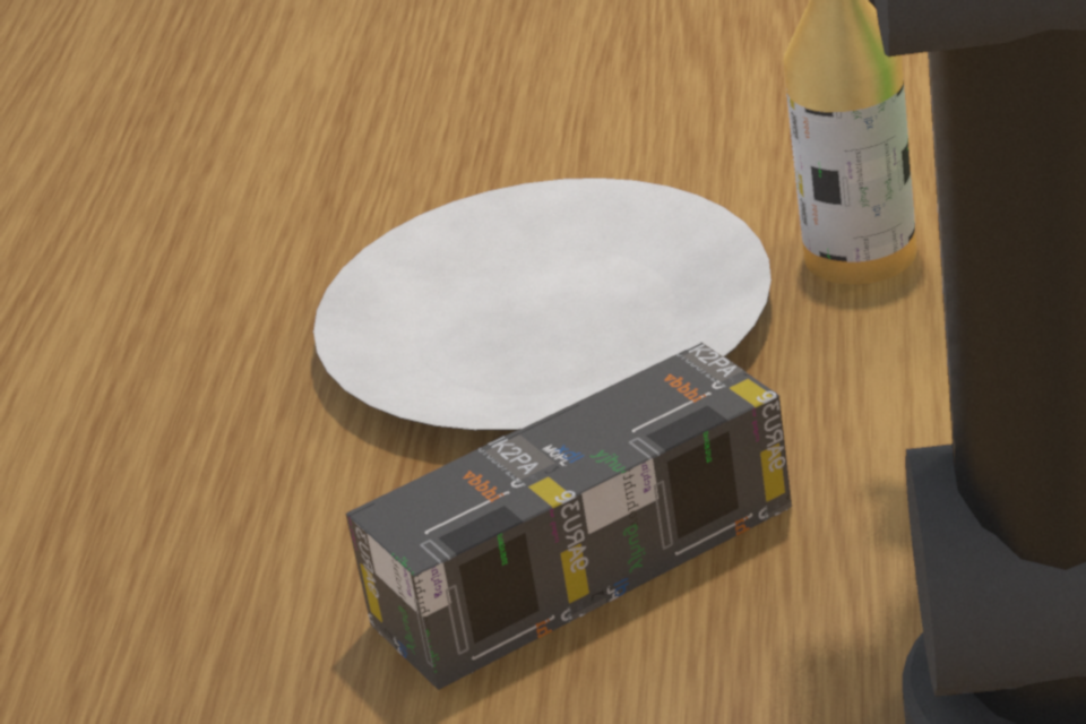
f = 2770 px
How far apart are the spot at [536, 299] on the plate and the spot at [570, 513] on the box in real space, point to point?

0.3 metres

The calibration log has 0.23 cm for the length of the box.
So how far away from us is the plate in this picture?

1.59 metres

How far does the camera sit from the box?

1.32 metres

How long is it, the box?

That 0.23 cm doesn't fit this picture. I'd estimate 0.23 metres.

